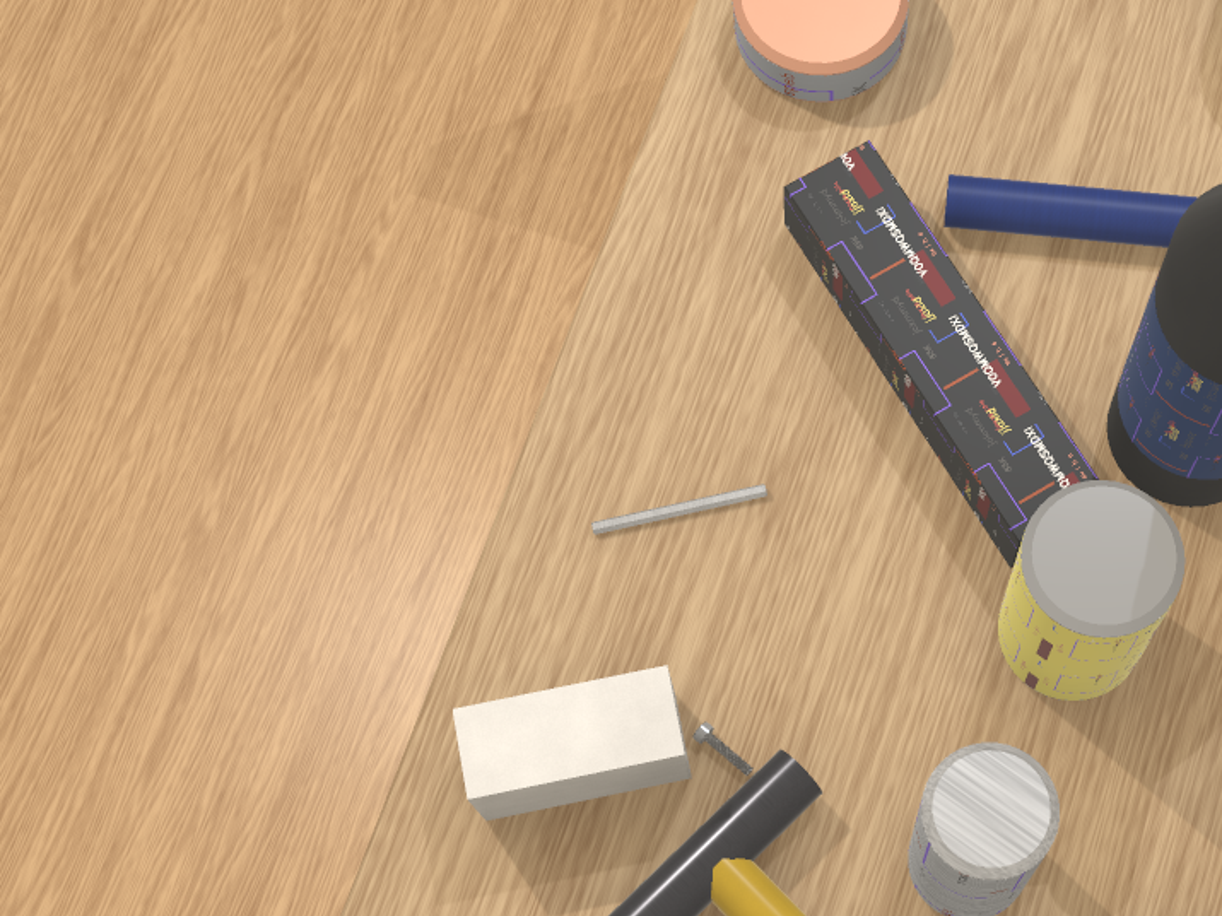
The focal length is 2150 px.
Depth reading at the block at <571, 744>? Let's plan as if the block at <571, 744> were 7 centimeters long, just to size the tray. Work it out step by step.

Real size: about 9.3 cm
Edge pixels: (462, 766), (680, 721)
Apparent size = sqrt((680 - 462)^2 + (766 - 721)^2) = 223 px
Distance = focal length * real size / apparent size = 2150 * 9.3 / 223 = 89.7 cm
